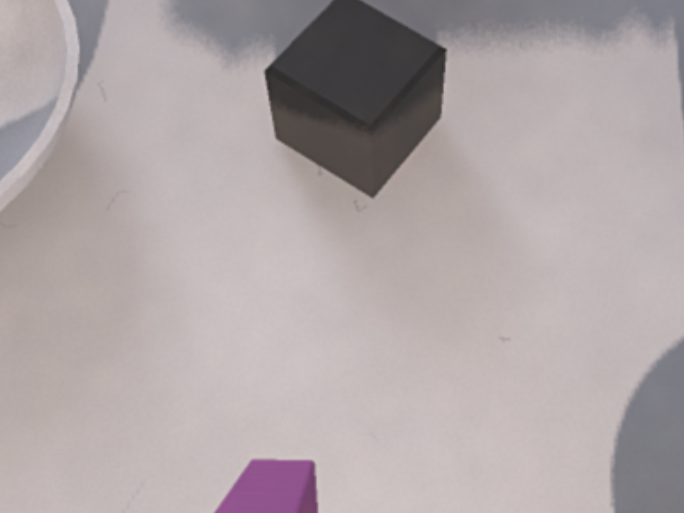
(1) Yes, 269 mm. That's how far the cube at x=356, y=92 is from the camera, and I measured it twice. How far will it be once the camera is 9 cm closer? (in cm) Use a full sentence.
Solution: That would be 17.9 cm.
